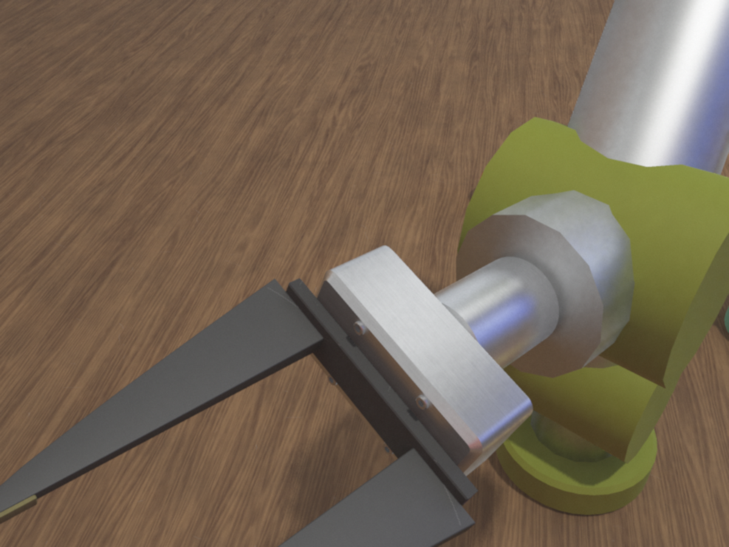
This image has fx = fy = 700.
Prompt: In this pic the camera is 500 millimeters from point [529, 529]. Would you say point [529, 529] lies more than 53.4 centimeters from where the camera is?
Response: no

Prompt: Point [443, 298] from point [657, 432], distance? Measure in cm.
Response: It comes to 40.3 centimeters.

